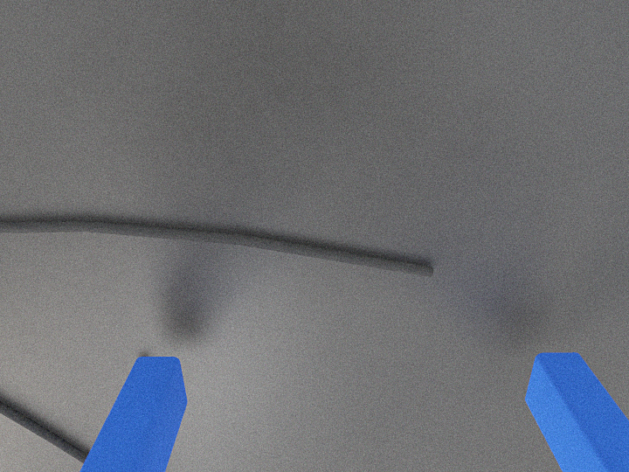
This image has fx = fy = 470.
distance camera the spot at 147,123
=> around 116 mm
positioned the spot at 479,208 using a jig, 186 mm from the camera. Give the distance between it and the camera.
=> 186 mm
